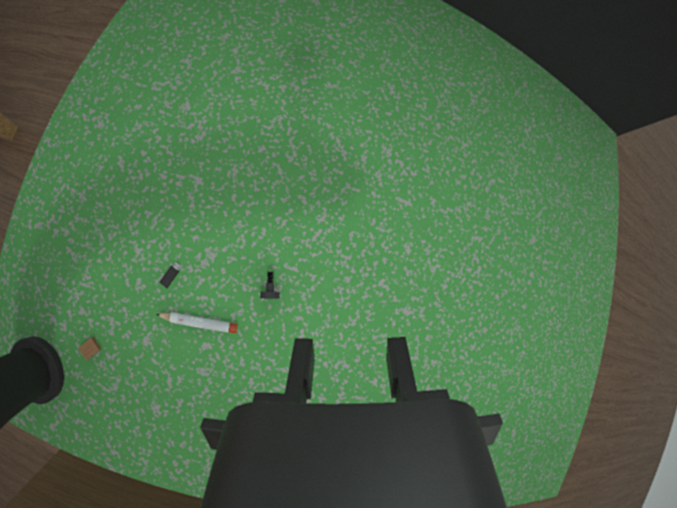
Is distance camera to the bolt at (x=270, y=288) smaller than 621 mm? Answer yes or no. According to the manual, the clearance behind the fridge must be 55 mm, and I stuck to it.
Yes.
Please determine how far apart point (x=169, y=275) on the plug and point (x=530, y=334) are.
580 mm.
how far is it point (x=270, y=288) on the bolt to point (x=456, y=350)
295 mm.
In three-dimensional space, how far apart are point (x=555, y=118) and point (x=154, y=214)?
779 mm.
